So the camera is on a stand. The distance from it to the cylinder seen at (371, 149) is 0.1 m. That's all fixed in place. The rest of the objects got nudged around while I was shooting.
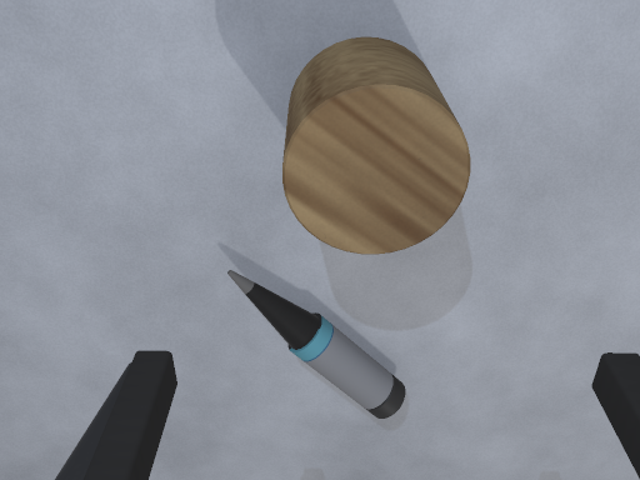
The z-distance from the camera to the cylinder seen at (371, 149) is 0.1 m.
